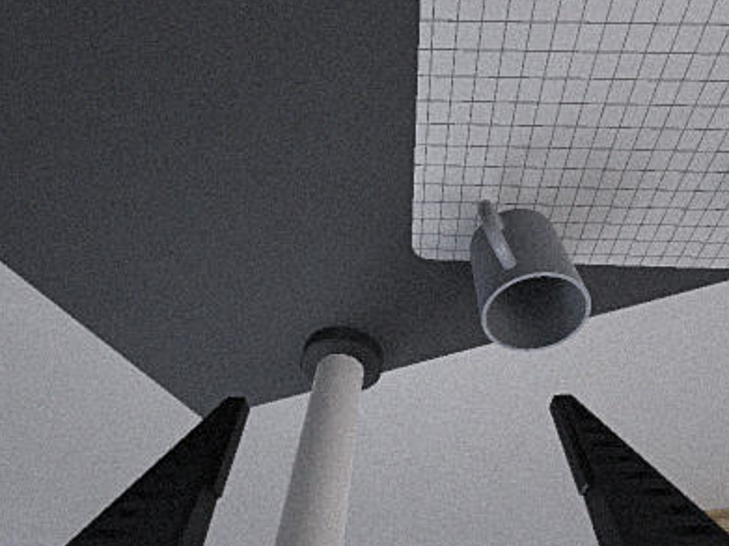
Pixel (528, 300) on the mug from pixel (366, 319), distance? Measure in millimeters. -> 163
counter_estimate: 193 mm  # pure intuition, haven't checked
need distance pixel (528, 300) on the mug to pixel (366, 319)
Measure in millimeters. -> 163
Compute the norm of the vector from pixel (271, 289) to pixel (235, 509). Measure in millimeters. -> 2486
